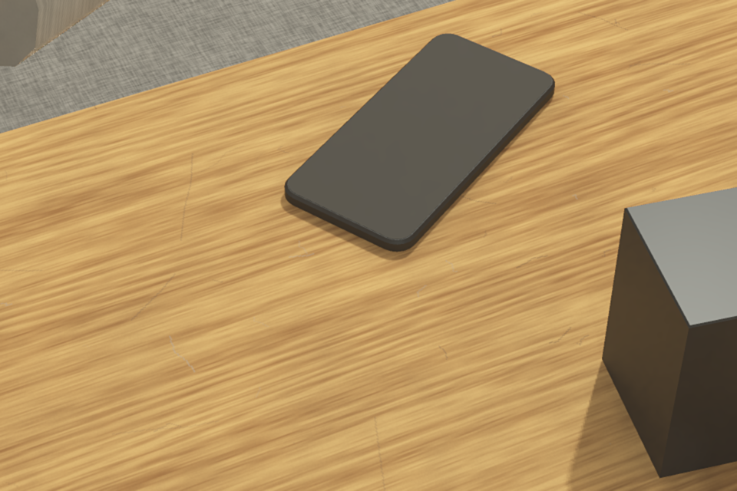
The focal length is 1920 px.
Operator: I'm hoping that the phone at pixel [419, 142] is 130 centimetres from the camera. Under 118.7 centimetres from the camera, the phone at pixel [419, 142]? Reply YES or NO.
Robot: YES
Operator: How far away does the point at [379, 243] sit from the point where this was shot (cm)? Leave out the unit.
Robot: 92.6
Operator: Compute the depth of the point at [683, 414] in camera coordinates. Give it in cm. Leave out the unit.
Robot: 80.2
